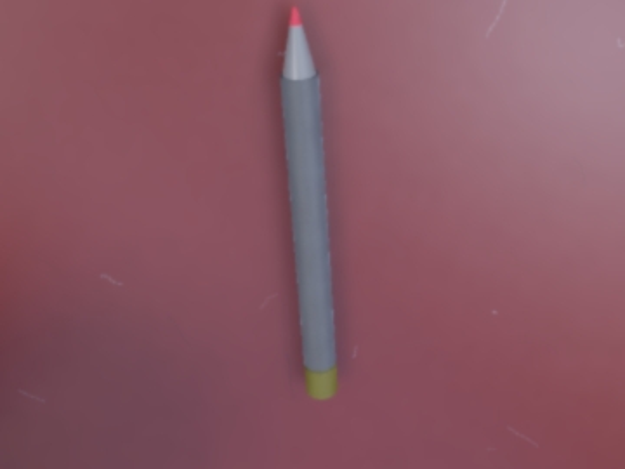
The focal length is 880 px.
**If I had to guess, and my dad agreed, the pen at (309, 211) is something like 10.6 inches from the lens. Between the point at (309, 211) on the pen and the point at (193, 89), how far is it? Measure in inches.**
1.5 inches.

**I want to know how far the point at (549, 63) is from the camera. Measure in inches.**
8.3 inches.

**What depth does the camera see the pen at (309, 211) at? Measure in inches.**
8.3 inches.

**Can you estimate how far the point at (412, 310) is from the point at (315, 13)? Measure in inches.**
3.5 inches.

